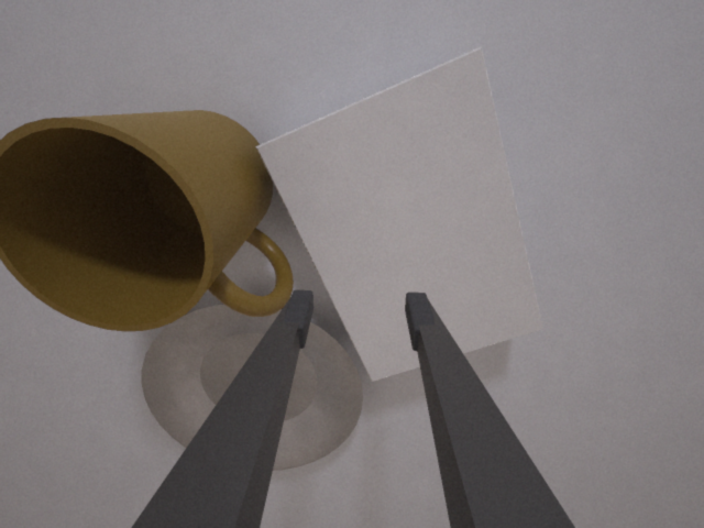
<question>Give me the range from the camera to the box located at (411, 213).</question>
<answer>19.3 cm from the camera.</answer>
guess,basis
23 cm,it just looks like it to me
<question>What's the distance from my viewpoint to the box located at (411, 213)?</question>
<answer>It's about 19.3 cm away.</answer>
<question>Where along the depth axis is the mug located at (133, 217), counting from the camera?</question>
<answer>About 20.4 cm from the camera.</answer>
